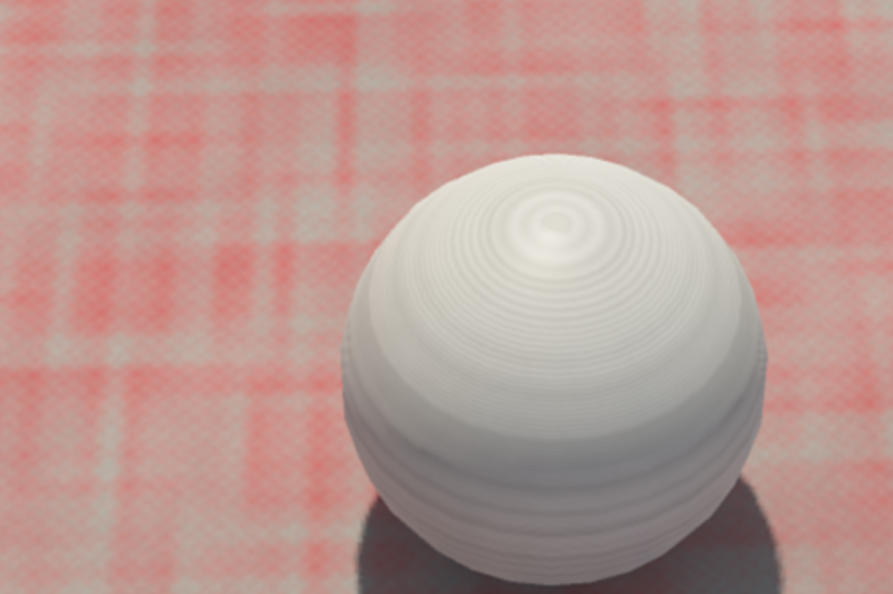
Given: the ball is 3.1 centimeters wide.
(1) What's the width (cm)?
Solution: 3.1
